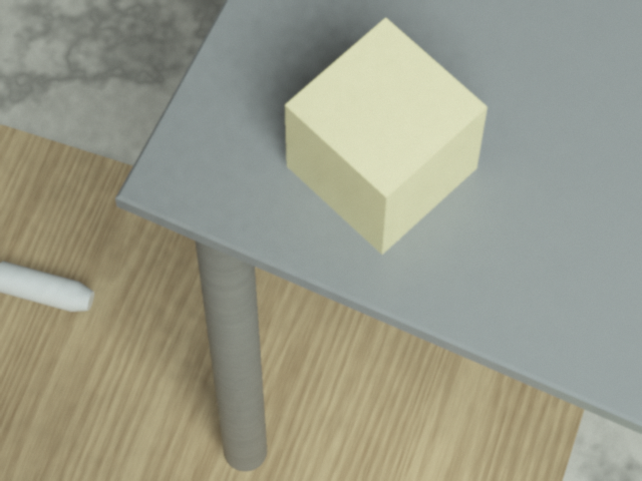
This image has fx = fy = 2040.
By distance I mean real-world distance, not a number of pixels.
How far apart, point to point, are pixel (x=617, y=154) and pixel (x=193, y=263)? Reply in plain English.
Going straight from pixel (x=617, y=154) to pixel (x=193, y=263) covers 31.6 cm.
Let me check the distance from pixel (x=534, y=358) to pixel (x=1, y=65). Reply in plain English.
A string stretched from pixel (x=534, y=358) to pixel (x=1, y=65) would measure 41.7 cm.
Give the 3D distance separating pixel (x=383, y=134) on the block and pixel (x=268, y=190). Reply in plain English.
Measured in 3D, the distance from pixel (x=383, y=134) on the block to pixel (x=268, y=190) is 5.1 cm.
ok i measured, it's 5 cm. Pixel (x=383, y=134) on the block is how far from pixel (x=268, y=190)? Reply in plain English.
The straight-line distance between pixel (x=383, y=134) on the block and pixel (x=268, y=190) is 5 cm.
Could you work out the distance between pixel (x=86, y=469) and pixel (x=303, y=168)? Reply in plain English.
Straight-line distance, pixel (x=86, y=469) to pixel (x=303, y=168): 28.7 cm.
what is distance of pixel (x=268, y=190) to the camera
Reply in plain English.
Seen from the camera, pixel (x=268, y=190) lies at a depth of 58.3 cm.
